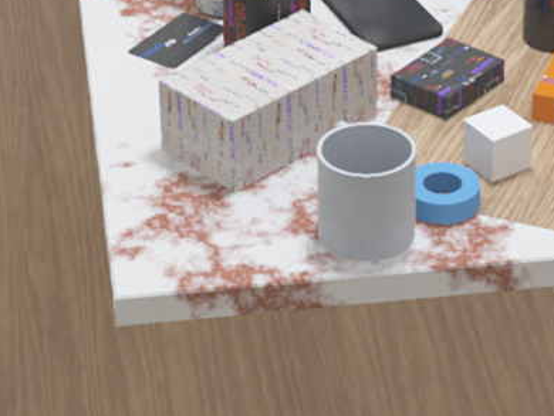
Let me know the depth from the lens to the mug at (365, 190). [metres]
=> 1.9 m.
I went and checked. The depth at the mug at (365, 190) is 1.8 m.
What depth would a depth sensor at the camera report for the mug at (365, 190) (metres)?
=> 1.8 m.
